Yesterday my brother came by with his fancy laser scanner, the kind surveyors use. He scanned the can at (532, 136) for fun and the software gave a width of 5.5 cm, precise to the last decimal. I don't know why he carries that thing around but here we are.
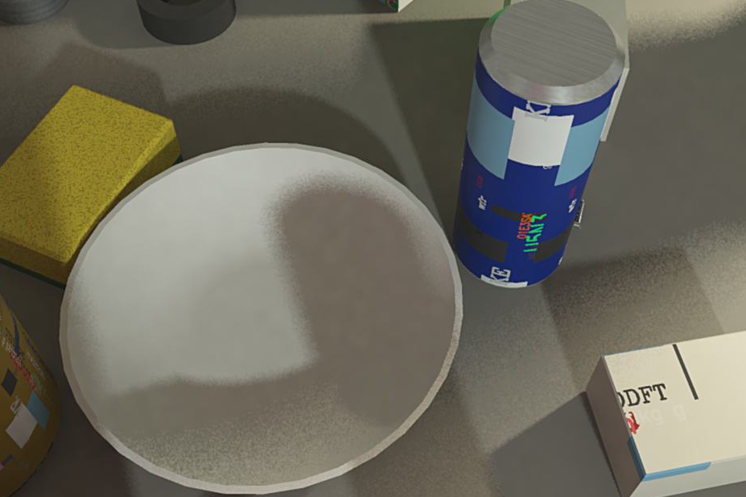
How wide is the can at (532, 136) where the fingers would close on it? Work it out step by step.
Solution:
True size ≈ 5.5 cm, as given
There's nothing to calculate: the width is 5.5 cm.
